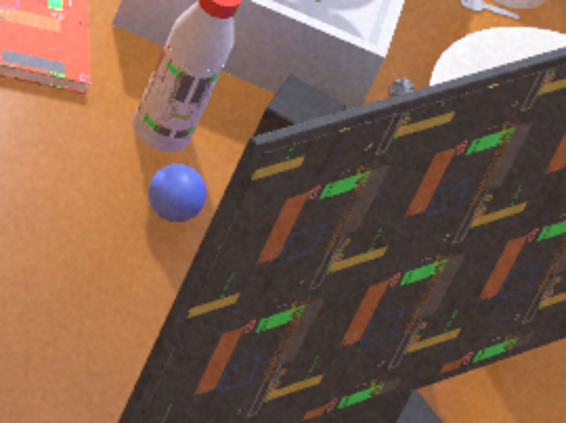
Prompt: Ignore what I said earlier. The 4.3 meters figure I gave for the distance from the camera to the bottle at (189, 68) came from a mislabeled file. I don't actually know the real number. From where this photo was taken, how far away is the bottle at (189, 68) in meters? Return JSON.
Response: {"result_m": 3.54}

